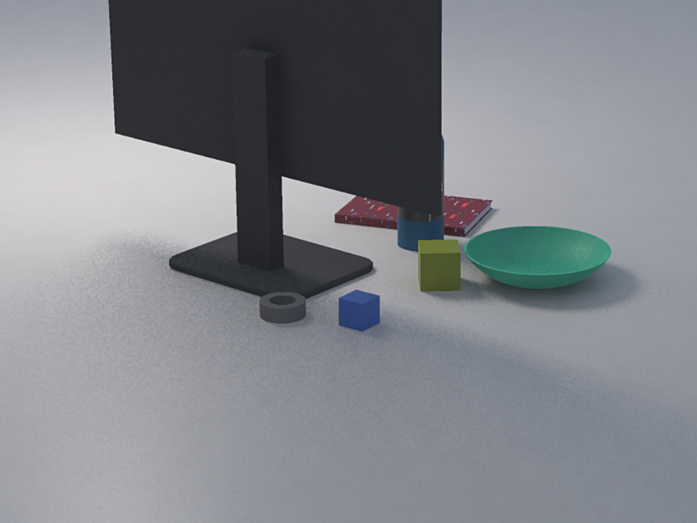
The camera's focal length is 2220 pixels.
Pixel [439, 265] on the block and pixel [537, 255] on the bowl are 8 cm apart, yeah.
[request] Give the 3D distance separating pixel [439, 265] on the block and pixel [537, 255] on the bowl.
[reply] The distance from pixel [439, 265] on the block to pixel [537, 255] on the bowl is 8 cm.
